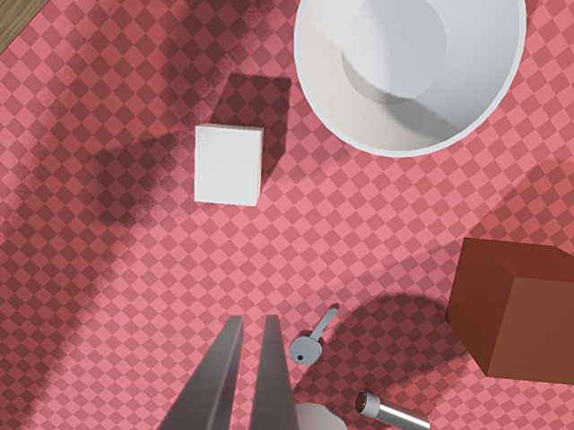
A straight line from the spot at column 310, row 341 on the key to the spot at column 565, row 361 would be 13.9 cm long.
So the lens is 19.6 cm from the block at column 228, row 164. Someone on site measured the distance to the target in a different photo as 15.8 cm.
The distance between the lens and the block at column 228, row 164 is 19.6 cm.
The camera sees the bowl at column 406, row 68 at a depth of 20.6 cm.
